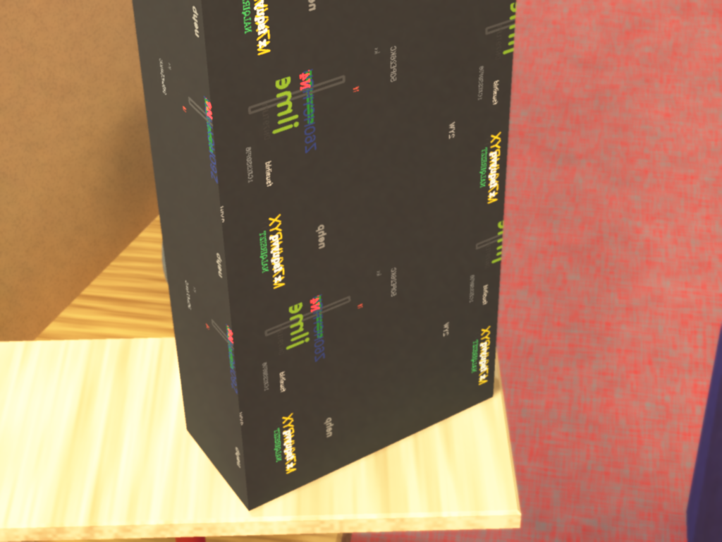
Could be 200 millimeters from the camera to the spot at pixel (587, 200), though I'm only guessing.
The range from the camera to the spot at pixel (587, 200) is 2093 millimeters.
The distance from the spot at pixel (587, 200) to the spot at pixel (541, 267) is 180 millimeters.
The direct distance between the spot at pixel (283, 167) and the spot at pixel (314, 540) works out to 309 millimeters.
